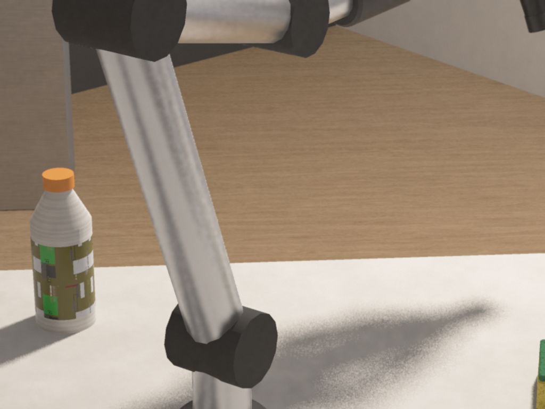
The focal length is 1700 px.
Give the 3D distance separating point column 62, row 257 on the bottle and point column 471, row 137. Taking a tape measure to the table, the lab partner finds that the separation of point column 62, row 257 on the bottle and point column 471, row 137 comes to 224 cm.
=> 224 cm.
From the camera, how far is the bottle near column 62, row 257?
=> Roughly 129 cm.
